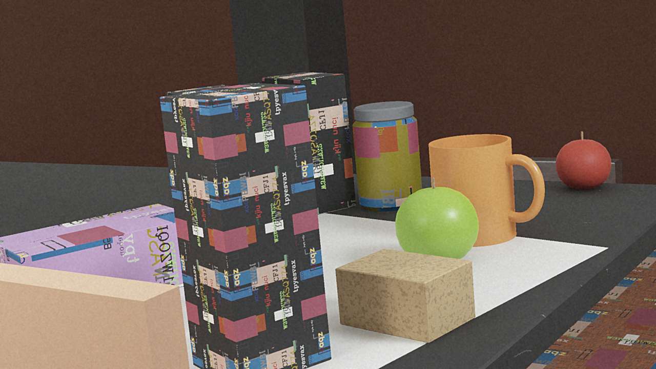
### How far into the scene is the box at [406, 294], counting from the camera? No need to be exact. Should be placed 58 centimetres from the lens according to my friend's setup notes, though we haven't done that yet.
71 centimetres

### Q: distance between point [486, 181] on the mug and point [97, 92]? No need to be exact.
438 centimetres

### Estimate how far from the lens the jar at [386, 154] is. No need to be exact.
111 centimetres

